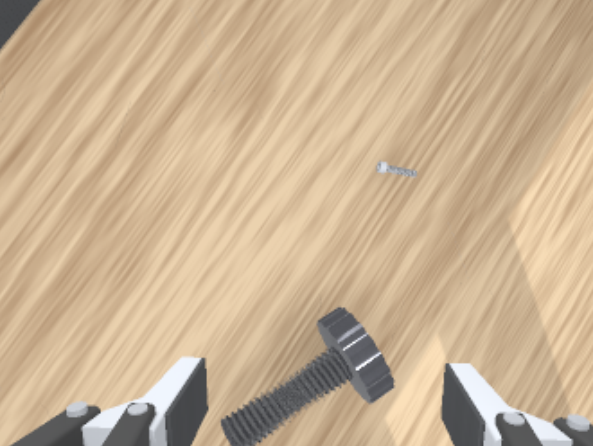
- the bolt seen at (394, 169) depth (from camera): 0.233 meters
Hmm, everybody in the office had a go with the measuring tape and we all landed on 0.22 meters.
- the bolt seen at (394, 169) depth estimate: 0.22 meters
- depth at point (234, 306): 0.203 meters
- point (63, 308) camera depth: 0.186 meters
